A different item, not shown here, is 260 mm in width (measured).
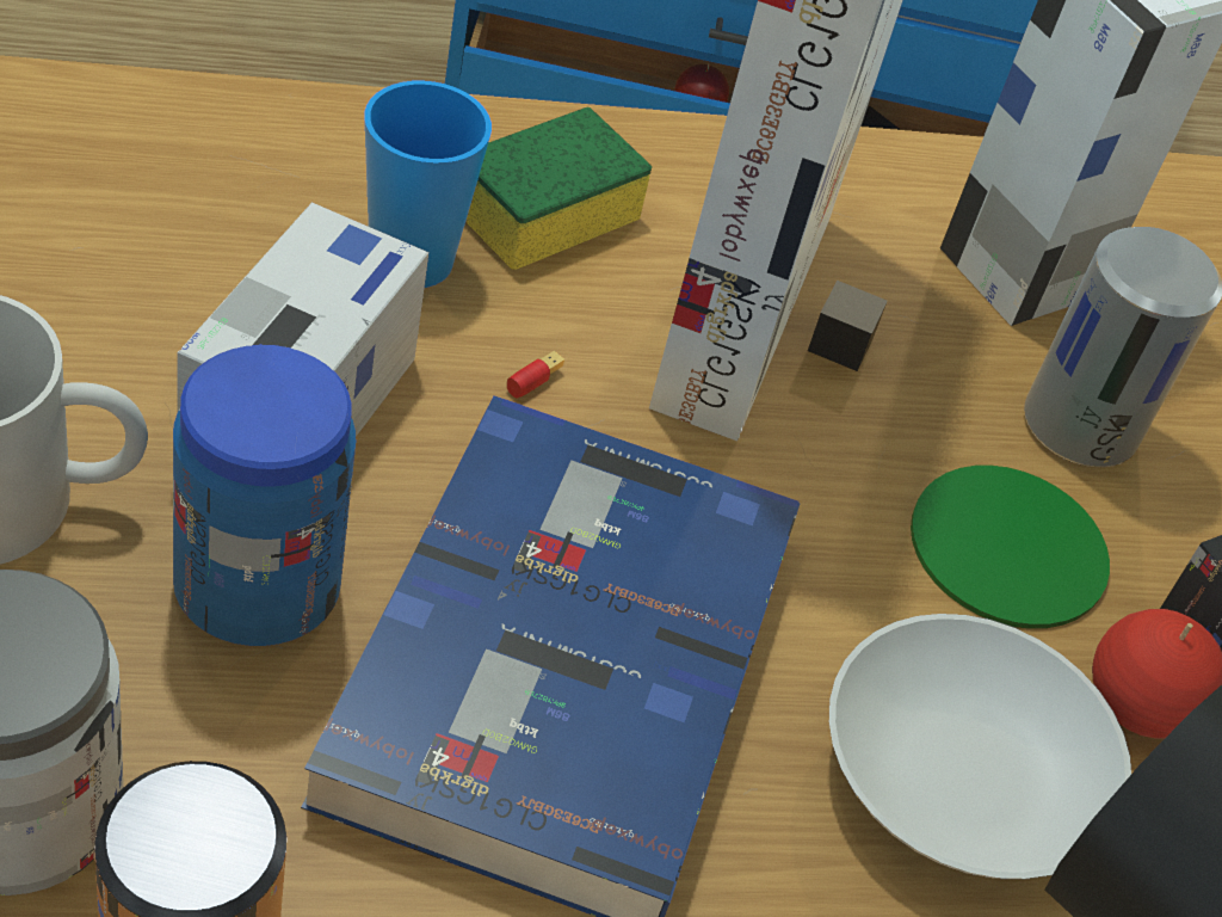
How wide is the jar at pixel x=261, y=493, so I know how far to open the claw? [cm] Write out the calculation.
Distance from the camera: about 82.7 cm
Endpoints: (173, 495), (350, 495)
Size in pixels = 350 - 173 = 177 px
Focal length: about 1930 px
Physical size = distance from the camera * size in pixels / focal length = 82.7 * 177 / 1930 = 7.6 cm
